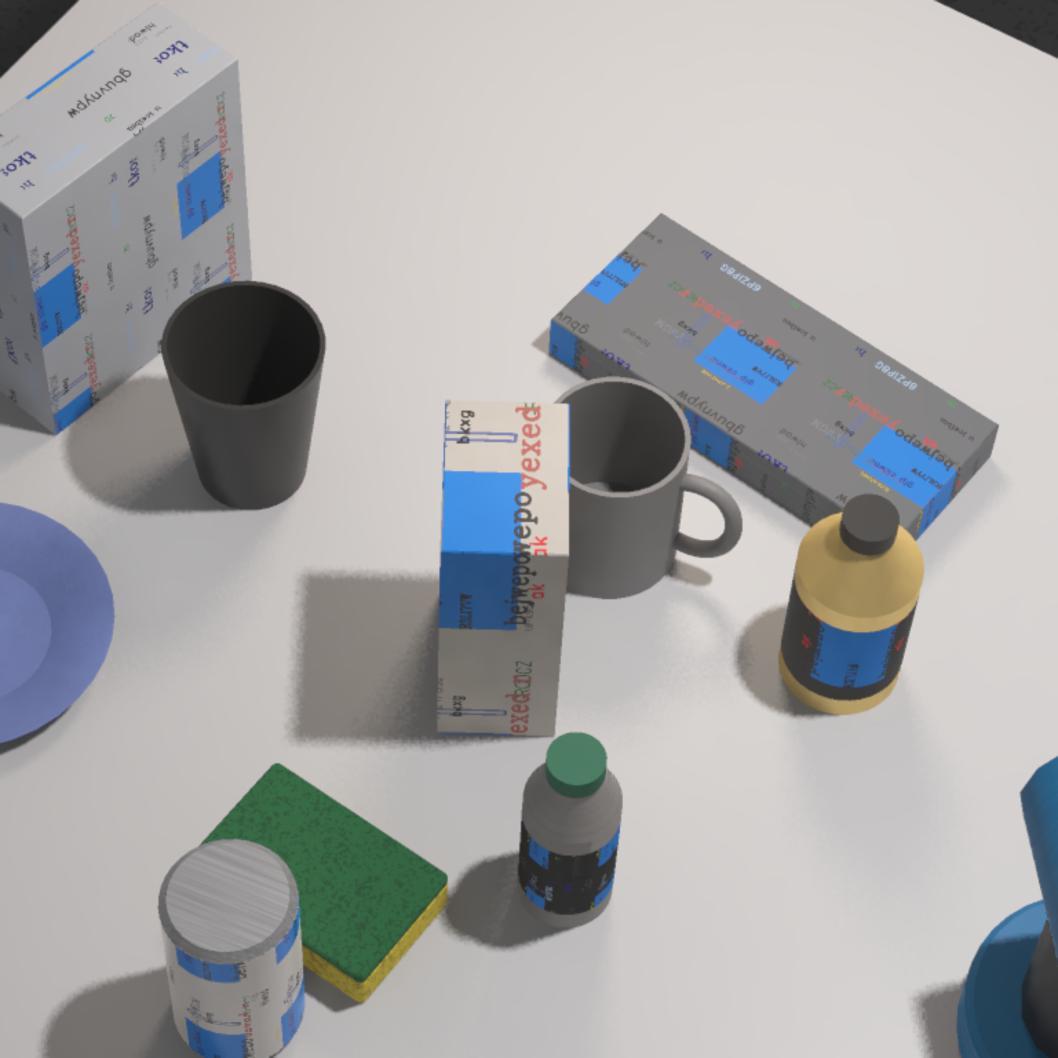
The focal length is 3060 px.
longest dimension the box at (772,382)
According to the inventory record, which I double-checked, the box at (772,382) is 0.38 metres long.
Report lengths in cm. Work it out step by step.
Real size: about 38.0 cm (as stated)
Answer: 38.0 cm
